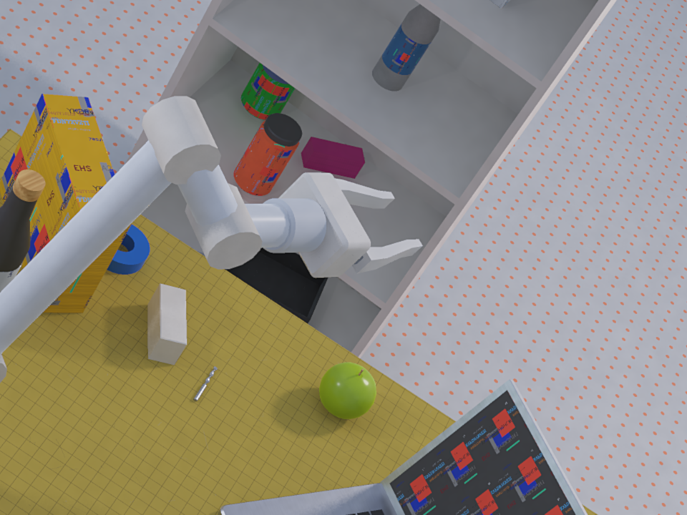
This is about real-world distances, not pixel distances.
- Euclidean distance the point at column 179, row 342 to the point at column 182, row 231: 5 feet
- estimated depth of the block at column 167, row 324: 7.6 feet
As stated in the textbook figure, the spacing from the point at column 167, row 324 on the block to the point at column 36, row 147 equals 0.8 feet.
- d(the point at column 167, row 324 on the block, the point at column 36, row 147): 0.8 feet
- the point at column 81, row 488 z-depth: 6.8 feet
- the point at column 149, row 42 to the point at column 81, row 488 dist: 6.8 feet
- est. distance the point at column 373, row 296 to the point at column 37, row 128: 4.1 feet
